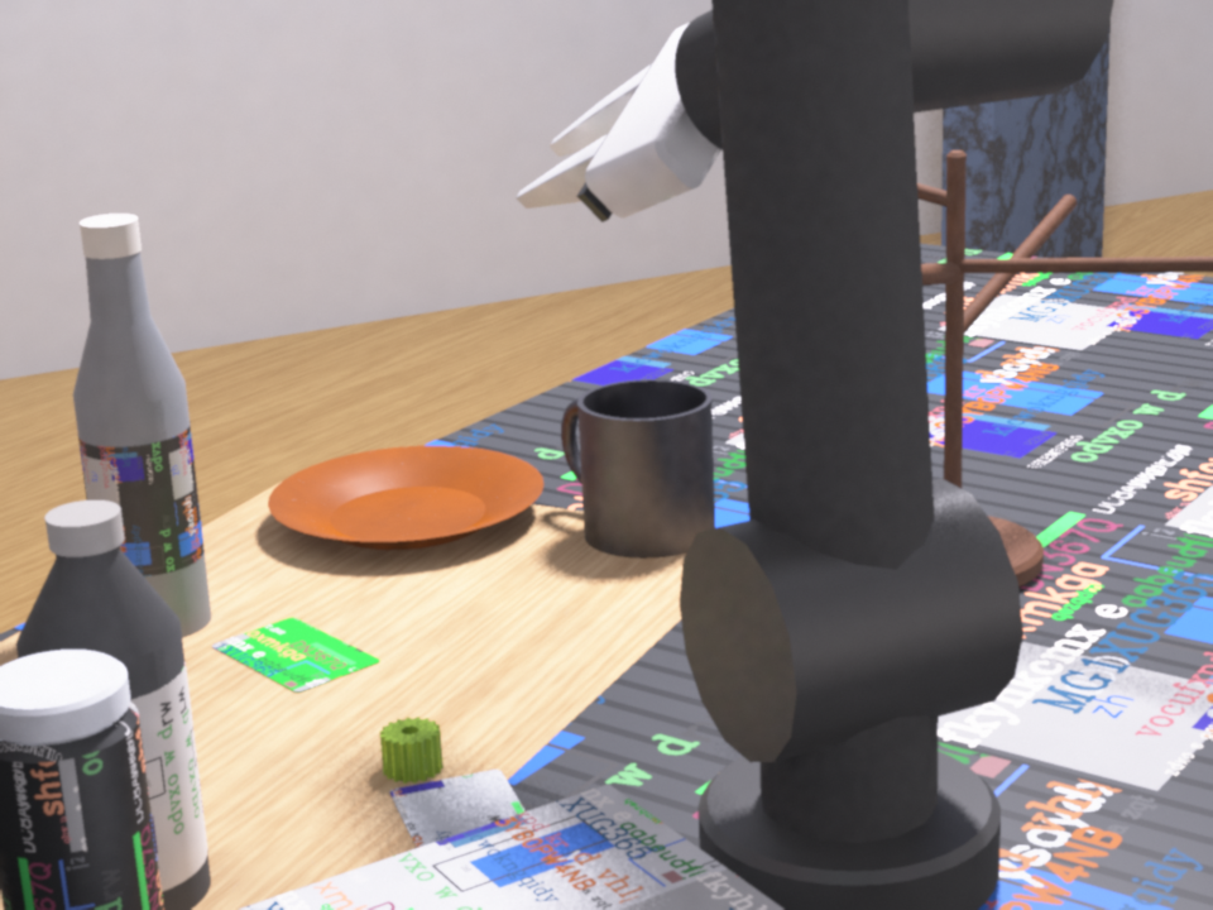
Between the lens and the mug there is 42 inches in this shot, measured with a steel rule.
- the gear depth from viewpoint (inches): 33.8
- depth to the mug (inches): 42
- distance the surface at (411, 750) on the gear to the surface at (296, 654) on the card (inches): 5.8
